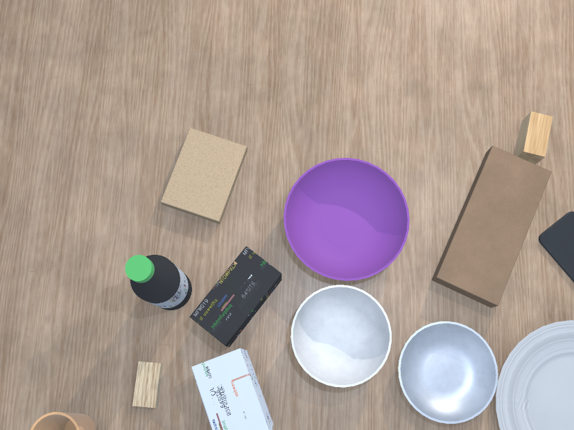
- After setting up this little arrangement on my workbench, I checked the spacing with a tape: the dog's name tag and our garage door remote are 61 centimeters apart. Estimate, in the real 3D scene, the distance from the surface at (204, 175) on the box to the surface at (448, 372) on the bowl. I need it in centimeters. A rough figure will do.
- Around 45 centimeters
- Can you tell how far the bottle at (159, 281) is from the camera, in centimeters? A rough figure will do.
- Around 80 centimeters
